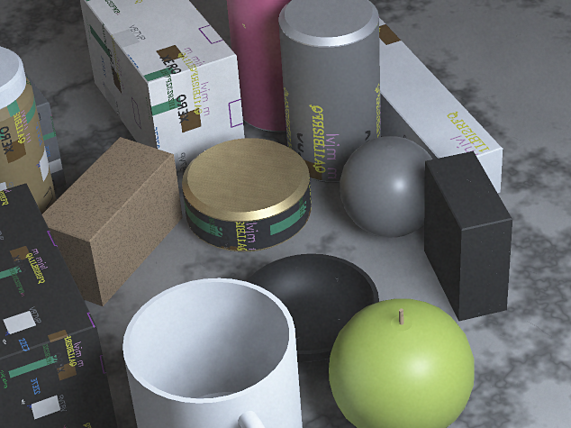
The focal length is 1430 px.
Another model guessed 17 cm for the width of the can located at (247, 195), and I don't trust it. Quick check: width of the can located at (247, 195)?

Close to 8.3 cm.

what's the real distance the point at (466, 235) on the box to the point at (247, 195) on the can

Looks like 16.6 cm.

